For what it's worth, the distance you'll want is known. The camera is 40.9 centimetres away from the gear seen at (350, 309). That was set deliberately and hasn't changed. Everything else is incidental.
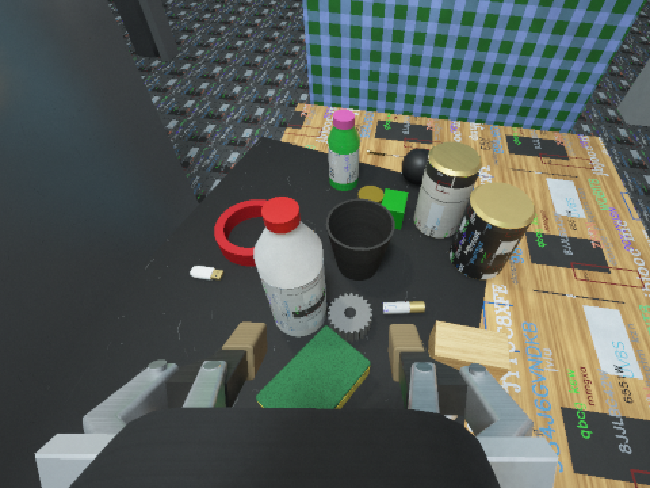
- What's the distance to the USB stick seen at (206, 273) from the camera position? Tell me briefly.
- 46.2 centimetres from the camera.
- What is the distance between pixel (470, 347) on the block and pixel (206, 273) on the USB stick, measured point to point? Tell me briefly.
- I get 32.5 centimetres.
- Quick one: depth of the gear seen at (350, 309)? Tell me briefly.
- Using the given value, 40.9 centimetres.
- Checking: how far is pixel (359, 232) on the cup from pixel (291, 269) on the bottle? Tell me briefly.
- Straight line: 17.6 centimetres.
